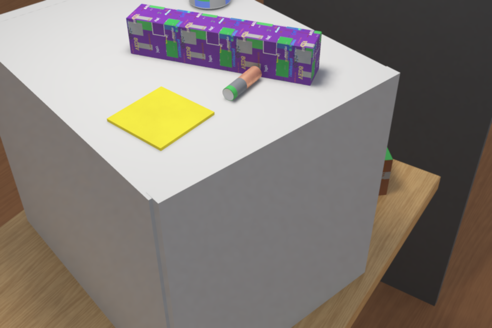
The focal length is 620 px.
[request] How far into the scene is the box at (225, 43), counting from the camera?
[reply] Approx. 25 in.
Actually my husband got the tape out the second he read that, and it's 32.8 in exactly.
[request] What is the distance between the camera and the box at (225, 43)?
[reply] 32.8 in.
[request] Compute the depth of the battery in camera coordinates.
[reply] Approx. 31.8 in.
